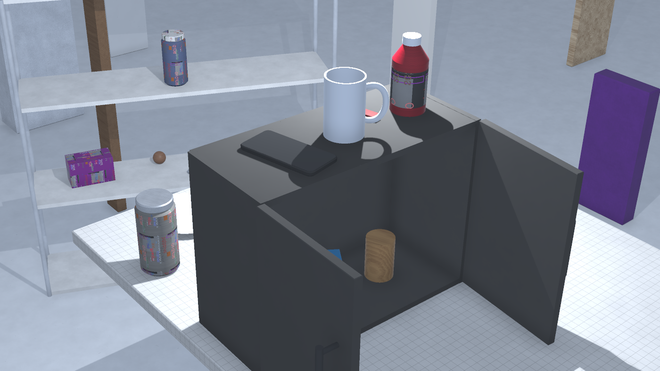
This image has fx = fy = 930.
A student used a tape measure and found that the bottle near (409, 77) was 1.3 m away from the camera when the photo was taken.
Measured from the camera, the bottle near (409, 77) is 1.3 m away.
